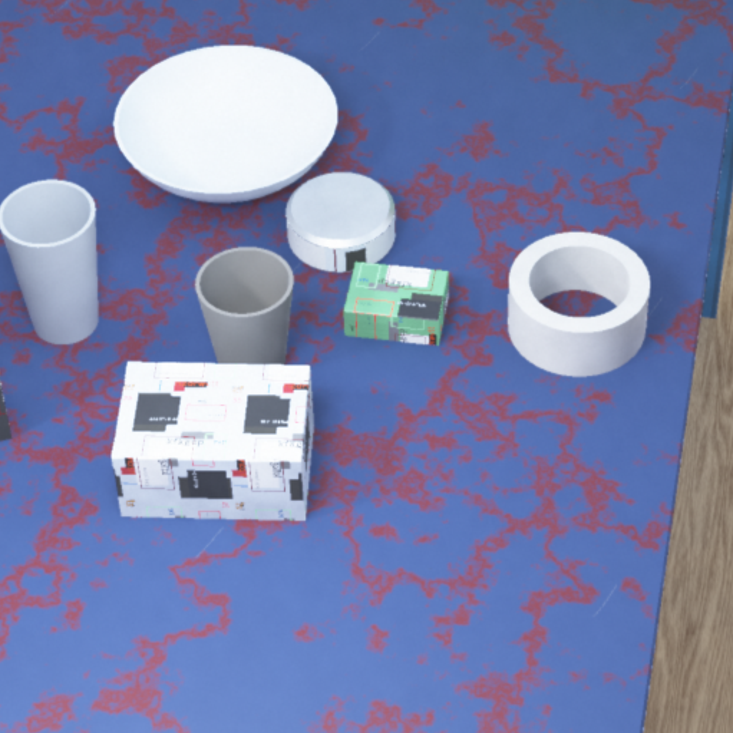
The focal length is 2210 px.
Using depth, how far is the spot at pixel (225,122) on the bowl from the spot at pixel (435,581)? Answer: 0.5 m
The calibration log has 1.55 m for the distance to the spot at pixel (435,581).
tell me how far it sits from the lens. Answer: 1.55 m
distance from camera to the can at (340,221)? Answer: 1.75 m
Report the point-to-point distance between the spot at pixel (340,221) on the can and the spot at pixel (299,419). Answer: 0.24 m
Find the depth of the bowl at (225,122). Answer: 1.88 m
